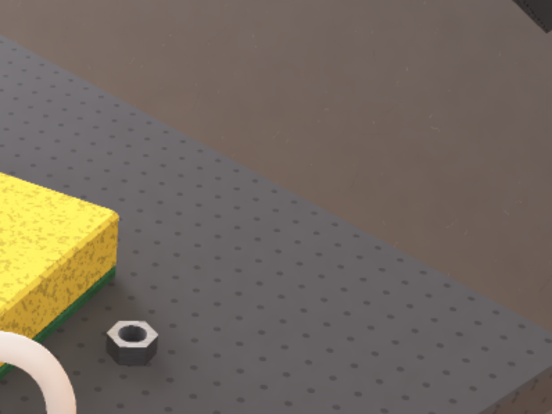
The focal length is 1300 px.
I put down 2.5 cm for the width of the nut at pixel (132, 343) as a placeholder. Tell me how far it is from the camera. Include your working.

Physical span ≈ 2.1 cm
Edges: (107, 343), (157, 343)
Apparent span = 157 - 107 = 50 px
Distance = focal length * physical span / apparent span = 1300 * 2.1 / 50 = 54.6 cm
